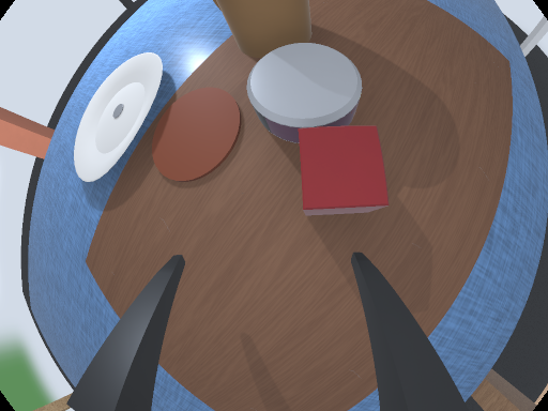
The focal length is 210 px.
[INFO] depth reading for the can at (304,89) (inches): 4.8
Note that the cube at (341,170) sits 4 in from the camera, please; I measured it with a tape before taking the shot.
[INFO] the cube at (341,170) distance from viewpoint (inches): 4
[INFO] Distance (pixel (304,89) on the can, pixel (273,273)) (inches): 5.2
